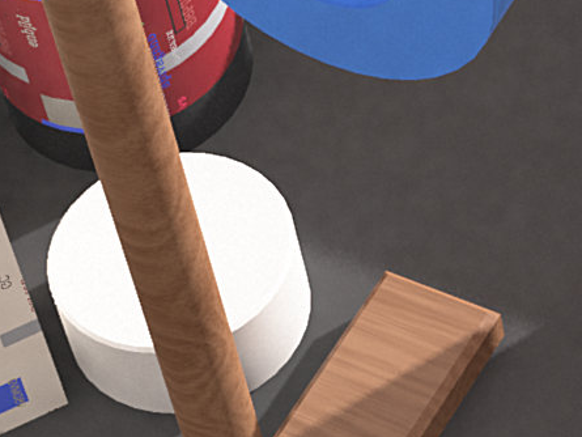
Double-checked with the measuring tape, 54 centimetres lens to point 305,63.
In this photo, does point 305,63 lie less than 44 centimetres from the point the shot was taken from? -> No.
